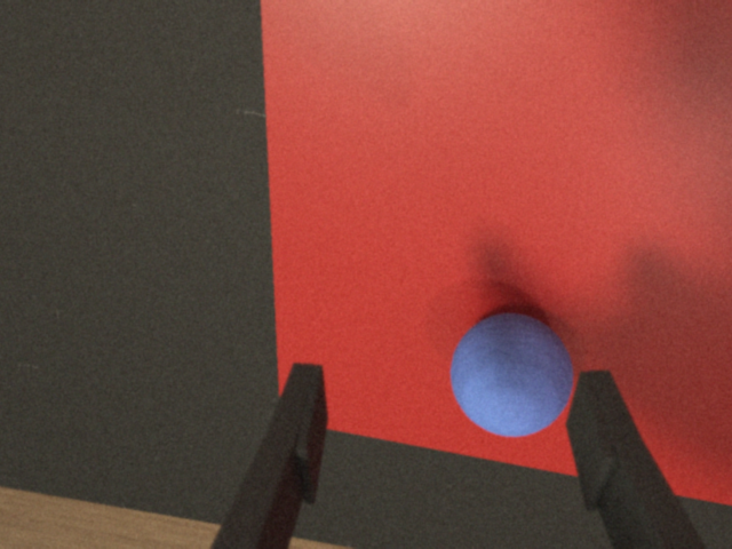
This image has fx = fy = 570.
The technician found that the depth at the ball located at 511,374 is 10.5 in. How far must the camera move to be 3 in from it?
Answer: 7.5 in.
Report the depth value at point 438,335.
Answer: 13.2 in.
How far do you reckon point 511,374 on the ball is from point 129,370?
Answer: 10.7 in.
